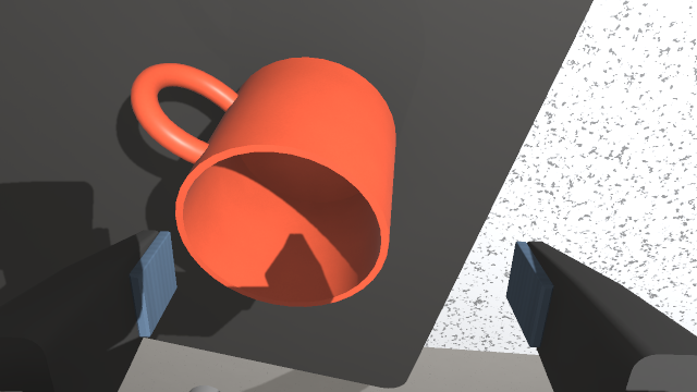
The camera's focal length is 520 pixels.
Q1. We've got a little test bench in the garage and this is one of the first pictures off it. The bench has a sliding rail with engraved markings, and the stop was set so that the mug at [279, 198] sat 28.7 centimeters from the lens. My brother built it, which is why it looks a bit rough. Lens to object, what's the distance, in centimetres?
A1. 28.7 centimeters.

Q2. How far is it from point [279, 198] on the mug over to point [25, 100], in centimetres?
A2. 14.3 centimeters.

